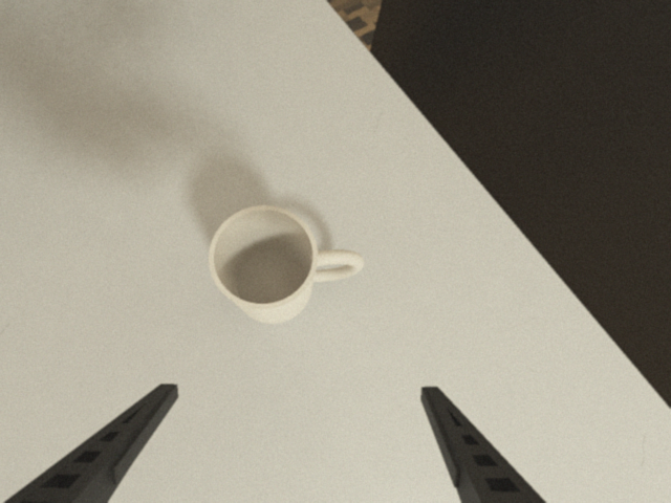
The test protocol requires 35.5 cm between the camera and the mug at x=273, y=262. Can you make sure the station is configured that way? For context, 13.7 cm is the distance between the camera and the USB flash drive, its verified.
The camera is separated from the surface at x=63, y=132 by 33.6 cm.
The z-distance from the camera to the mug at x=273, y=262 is 31.7 cm.
